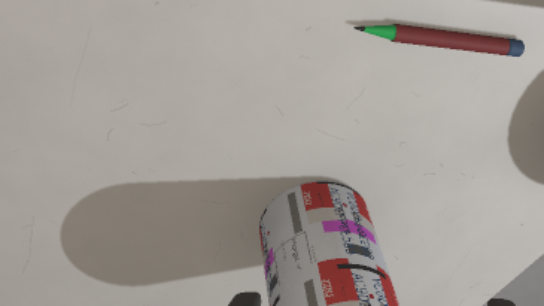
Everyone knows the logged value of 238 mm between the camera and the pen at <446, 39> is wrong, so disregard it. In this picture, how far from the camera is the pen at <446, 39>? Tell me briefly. I'd estimate 324 mm.
